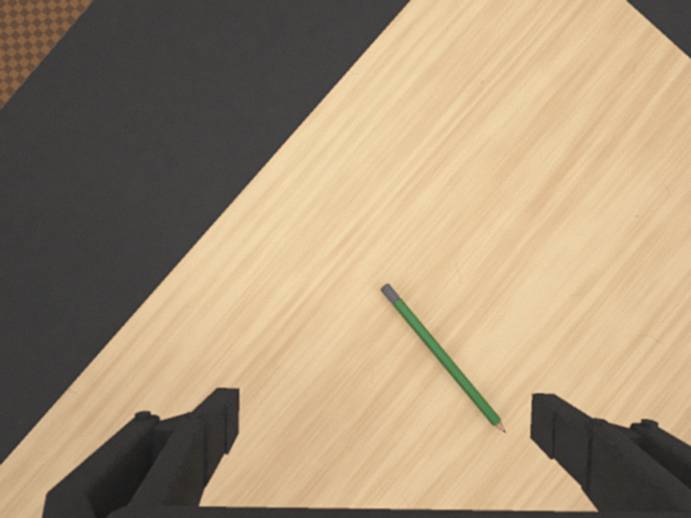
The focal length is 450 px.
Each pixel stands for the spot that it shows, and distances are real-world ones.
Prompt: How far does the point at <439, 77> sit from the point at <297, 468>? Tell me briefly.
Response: About 275 millimetres apart.

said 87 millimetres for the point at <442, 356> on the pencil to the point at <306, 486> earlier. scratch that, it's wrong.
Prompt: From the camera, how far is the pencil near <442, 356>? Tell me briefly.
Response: Estimated at 290 millimetres.

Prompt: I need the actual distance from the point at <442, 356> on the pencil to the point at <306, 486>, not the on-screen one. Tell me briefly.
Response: That's roughly 122 millimetres.

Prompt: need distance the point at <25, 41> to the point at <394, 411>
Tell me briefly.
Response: They're about 1400 millimetres apart.

